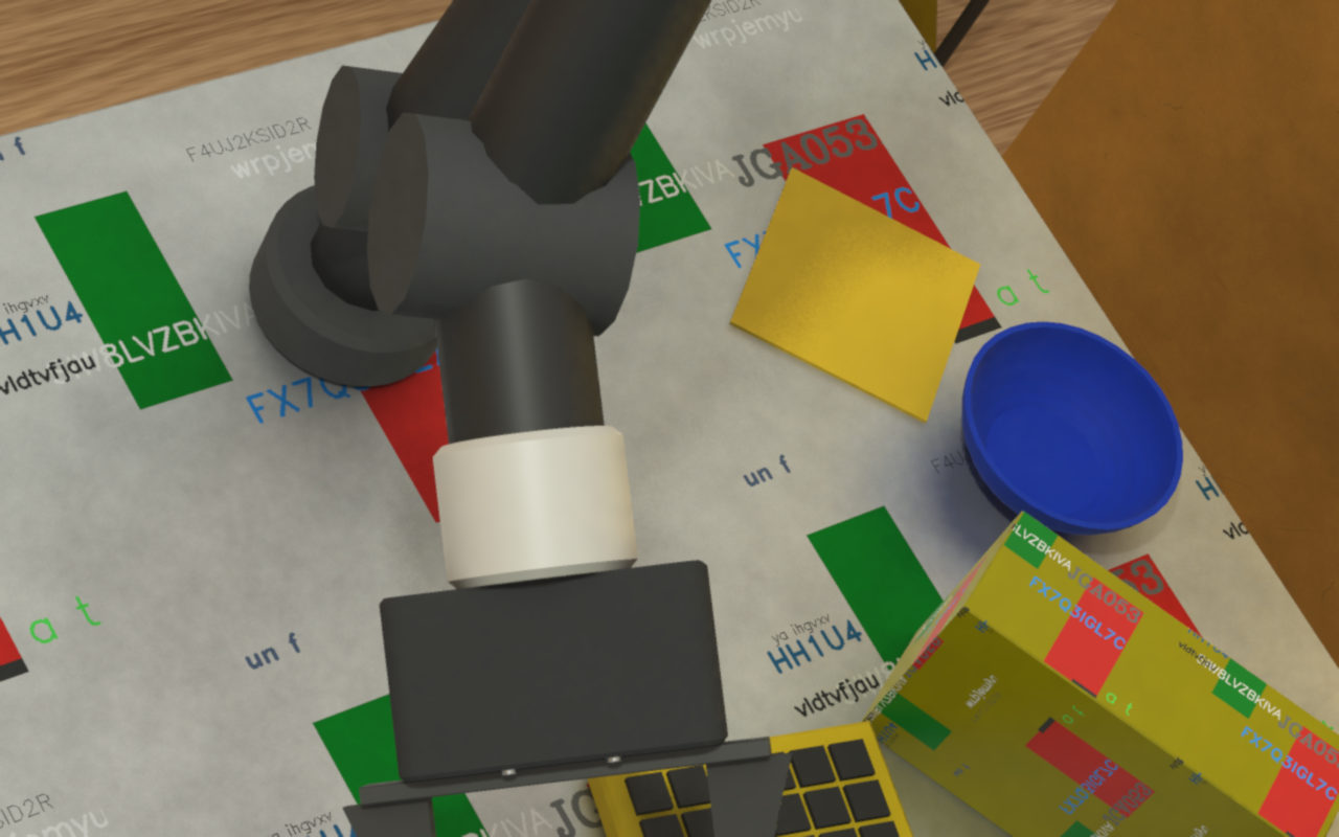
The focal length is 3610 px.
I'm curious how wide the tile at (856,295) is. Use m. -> 0.1
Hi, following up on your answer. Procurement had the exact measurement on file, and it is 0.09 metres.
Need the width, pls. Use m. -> 0.09
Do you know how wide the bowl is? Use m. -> 0.1
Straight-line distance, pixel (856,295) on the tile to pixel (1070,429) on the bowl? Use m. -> 0.1
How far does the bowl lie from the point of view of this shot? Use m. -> 1.49
